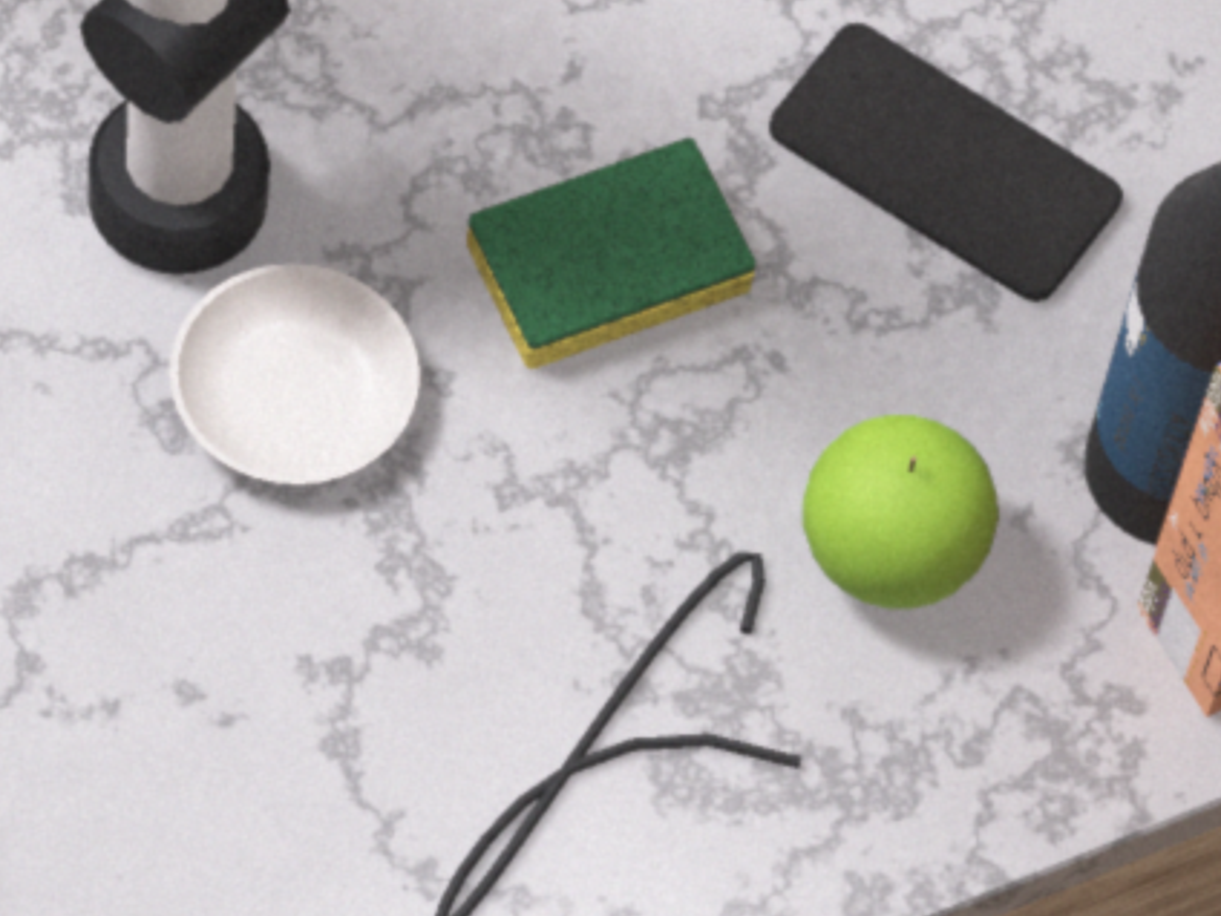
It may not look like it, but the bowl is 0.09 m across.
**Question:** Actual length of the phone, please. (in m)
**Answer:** 0.12 m

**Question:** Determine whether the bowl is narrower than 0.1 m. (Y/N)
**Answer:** Y

